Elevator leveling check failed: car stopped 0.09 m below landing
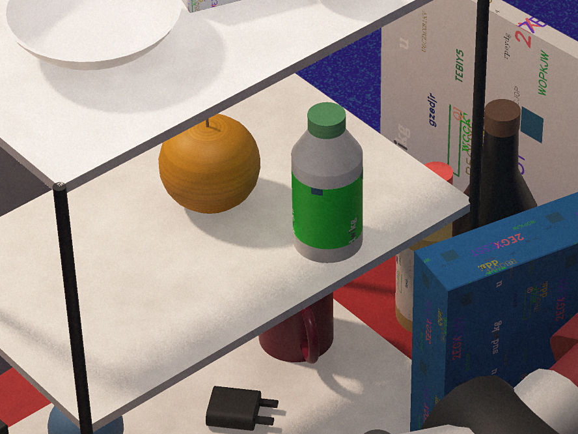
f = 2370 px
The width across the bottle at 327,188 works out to 0.06 m.
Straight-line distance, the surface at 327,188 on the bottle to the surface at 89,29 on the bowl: 0.24 m.
